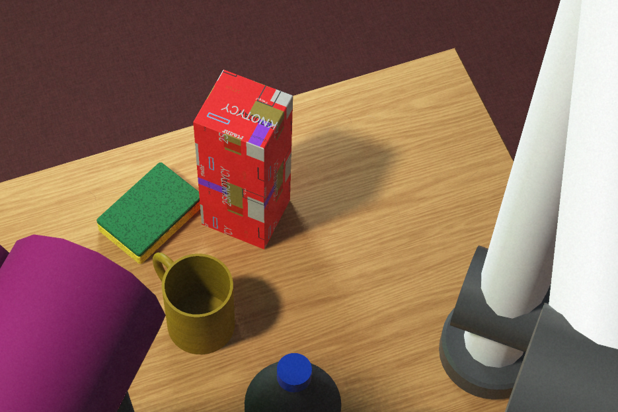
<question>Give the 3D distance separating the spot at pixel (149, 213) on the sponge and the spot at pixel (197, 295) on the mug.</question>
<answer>Roughly 0.4 ft</answer>
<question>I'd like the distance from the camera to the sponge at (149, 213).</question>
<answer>Roughly 5.2 ft</answer>
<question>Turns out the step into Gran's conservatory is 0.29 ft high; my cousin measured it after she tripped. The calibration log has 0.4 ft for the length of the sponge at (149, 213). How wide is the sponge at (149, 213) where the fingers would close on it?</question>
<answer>Roughly 0.3 ft</answer>
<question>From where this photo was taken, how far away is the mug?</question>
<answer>Roughly 5.7 ft</answer>
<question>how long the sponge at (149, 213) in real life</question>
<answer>0.4 ft</answer>
